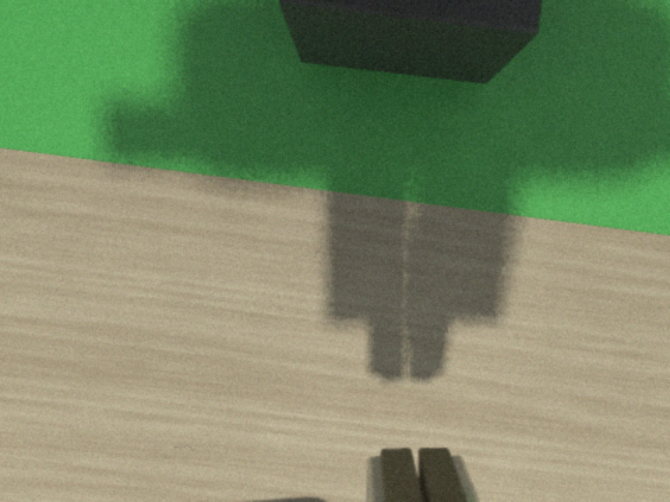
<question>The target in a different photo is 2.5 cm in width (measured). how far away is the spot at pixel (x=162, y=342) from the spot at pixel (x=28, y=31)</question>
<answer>8.8 cm</answer>
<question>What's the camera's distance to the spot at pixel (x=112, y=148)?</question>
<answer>16.8 cm</answer>
